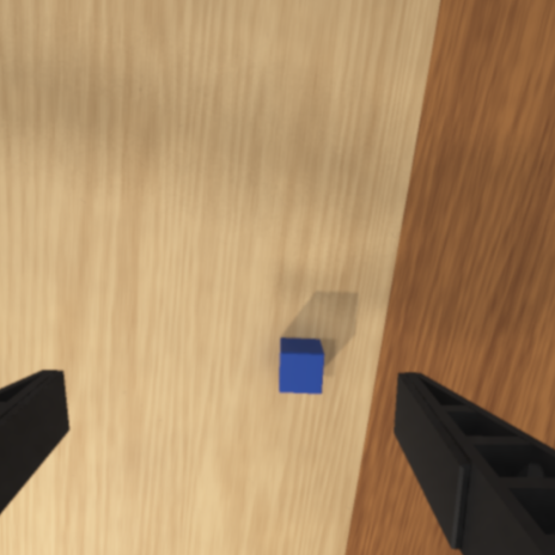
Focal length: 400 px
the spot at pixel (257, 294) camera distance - 9.5 in
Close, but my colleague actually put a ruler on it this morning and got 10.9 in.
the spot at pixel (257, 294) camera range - 10.9 in
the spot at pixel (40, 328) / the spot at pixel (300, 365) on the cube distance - 7.3 in
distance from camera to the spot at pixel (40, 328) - 11.1 in
